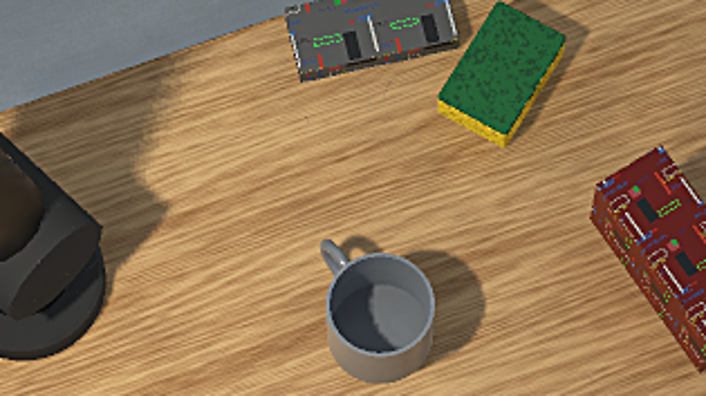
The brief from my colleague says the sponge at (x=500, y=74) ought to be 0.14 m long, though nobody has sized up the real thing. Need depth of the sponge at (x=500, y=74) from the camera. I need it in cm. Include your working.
Actual span ≈ 10.8 cm
Endpoints: (468, 127), (534, 20)
Span in the image = √((534 − 468)² + (127 − 20)²) = 126 px
Focal length ≈ 3290 px
Distance = focal length × actual span ÷ span in the image = 3290 × 10.8 ÷ 126 = 282.0 cm
